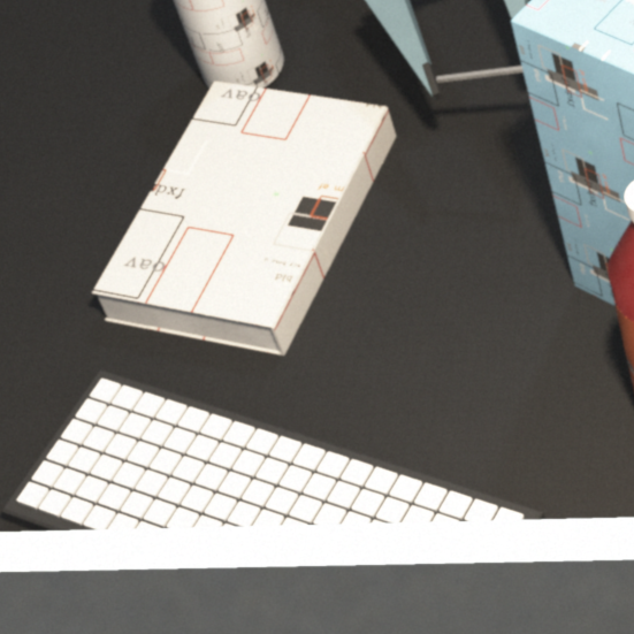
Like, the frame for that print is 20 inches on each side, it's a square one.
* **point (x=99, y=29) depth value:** 78.6 inches
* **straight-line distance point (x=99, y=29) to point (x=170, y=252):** 12 inches
